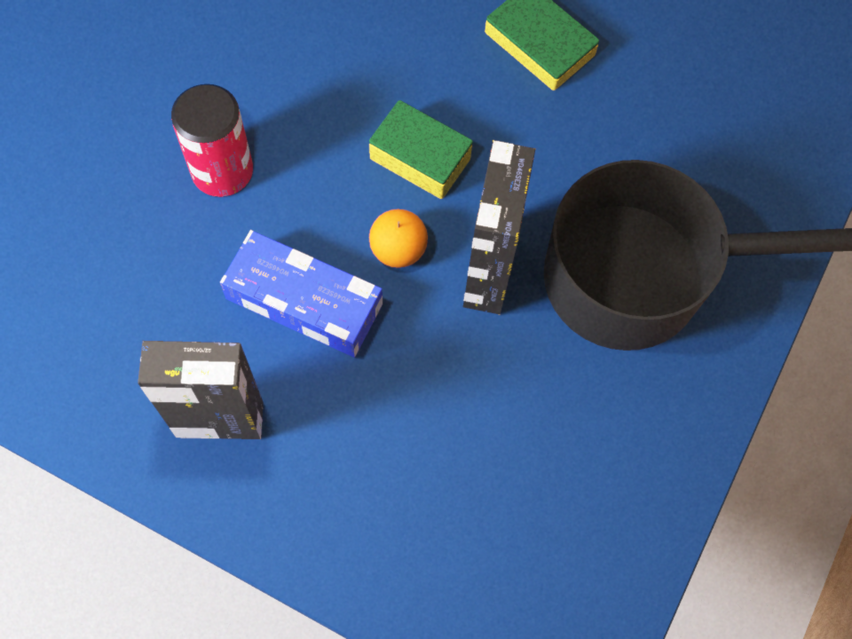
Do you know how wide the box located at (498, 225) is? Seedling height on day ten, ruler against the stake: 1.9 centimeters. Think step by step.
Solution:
Depth ≈ 97.9 cm
Edges: (475, 223), (519, 231)
Size in the image = sqrt((519 - 475)^2 + (231 - 223)^2) = 45 px
Focal length ≈ 1120 px
Actual size = depth * size in the image / focal length = 97.9 * 45 / 1120 = 3.9 cm
